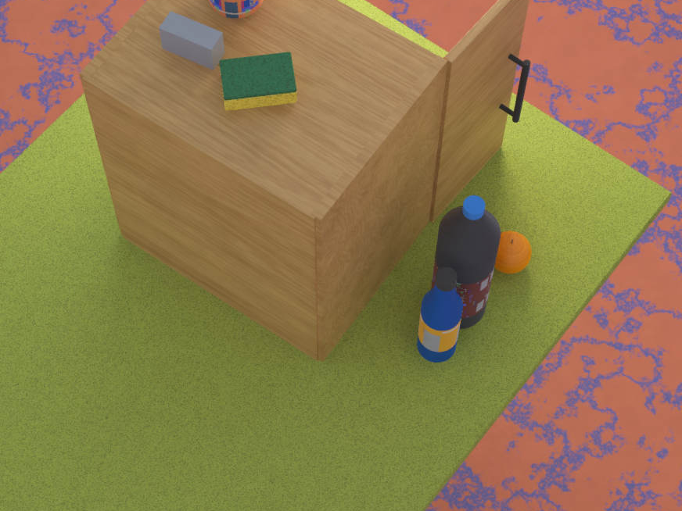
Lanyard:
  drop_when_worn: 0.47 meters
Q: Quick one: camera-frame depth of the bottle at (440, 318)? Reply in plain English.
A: Along the camera's viewing axis, the bottle at (440, 318) is 2.2 meters out.
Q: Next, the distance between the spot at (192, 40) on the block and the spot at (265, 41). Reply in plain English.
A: The straight-line distance between the spot at (192, 40) on the block and the spot at (265, 41) is 0.1 meters.
